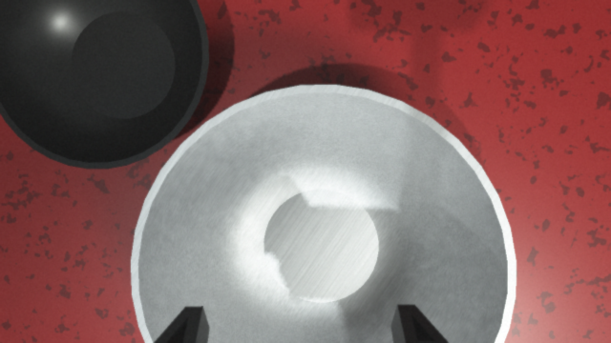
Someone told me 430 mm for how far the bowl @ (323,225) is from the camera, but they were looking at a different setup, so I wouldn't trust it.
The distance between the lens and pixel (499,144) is 215 mm.
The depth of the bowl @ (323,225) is 217 mm.
